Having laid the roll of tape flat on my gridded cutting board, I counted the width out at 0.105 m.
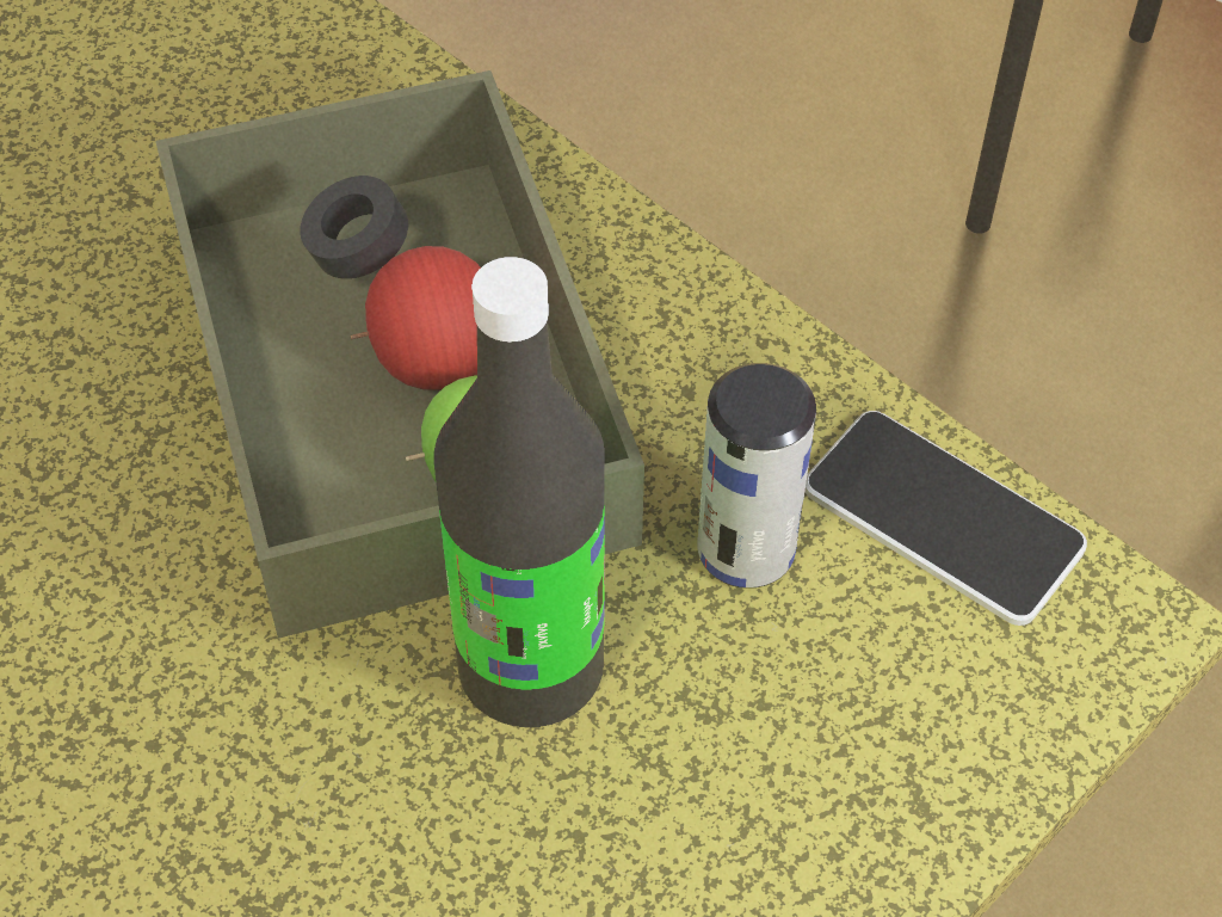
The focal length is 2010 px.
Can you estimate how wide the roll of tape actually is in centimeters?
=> 10.5 cm.
